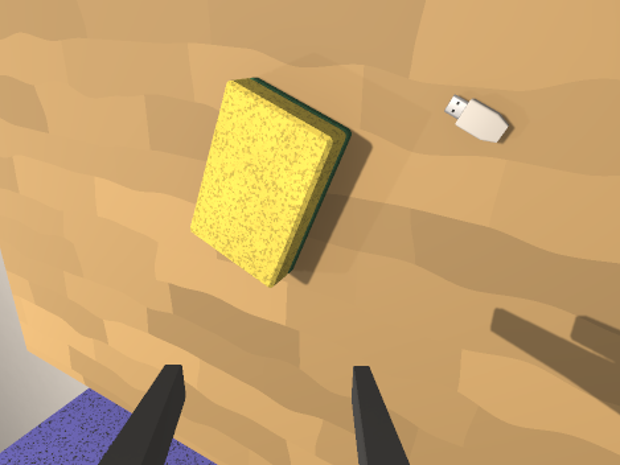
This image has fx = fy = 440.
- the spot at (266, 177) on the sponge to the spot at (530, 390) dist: 166 mm
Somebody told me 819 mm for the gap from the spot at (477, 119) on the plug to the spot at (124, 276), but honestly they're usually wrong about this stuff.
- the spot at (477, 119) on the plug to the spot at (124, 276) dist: 290 mm
